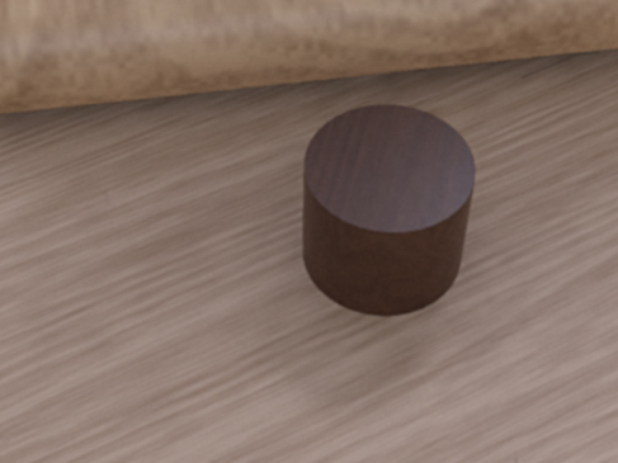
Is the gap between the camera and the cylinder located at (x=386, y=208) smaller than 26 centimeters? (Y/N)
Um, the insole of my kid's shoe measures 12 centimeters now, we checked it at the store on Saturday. Y
